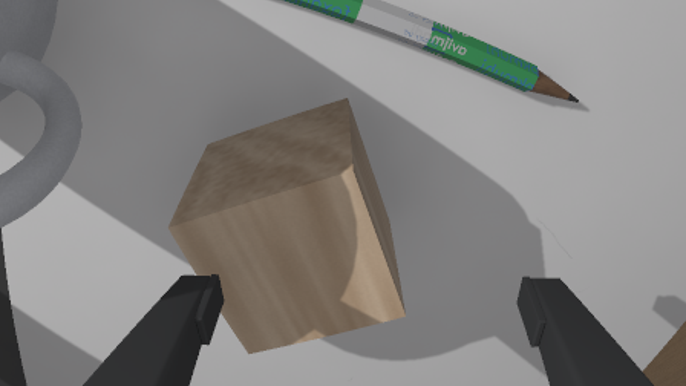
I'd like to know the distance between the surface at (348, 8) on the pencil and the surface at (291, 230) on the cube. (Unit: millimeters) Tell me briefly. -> Straight line: 62 mm.
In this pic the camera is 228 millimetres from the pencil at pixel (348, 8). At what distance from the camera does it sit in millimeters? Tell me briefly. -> 228 mm from the camera.
